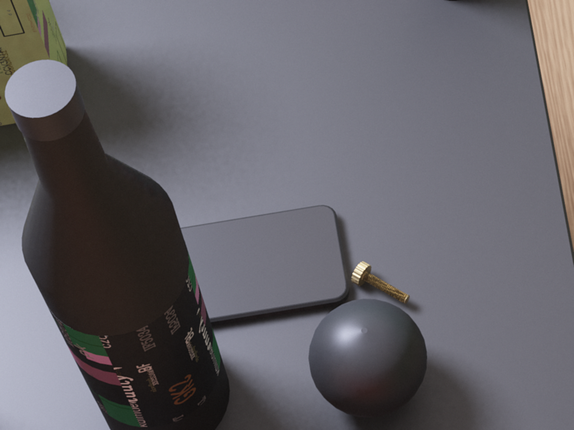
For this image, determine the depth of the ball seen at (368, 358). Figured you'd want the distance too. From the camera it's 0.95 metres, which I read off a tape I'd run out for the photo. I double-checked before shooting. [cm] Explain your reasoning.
Distance from the camera: about 95.0 cm, as given
There's nothing to calculate: the depth is 95.0 cm.
